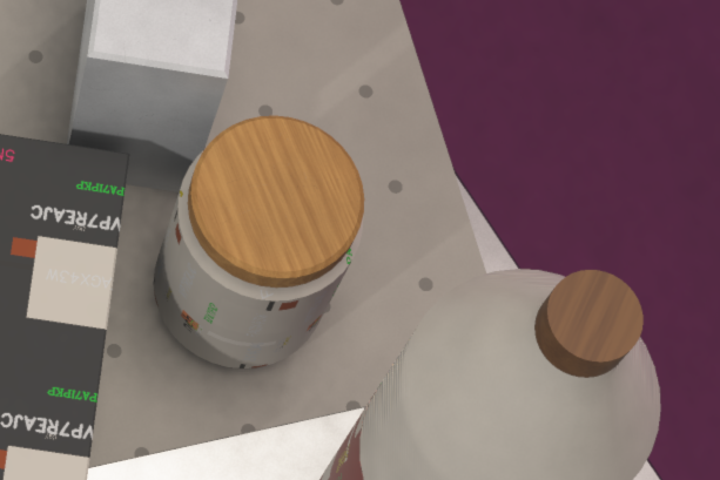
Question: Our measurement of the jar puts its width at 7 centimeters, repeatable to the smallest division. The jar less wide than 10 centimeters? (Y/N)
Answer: Y

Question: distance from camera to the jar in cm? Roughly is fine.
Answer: The depth is 99 centimeters.

